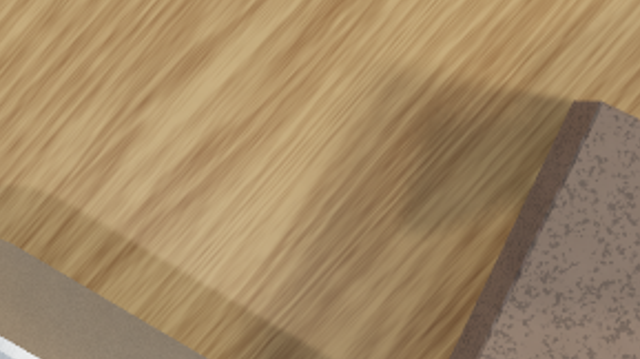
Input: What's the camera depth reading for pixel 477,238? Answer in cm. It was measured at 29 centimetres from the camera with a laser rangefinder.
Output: 29 centimetres.
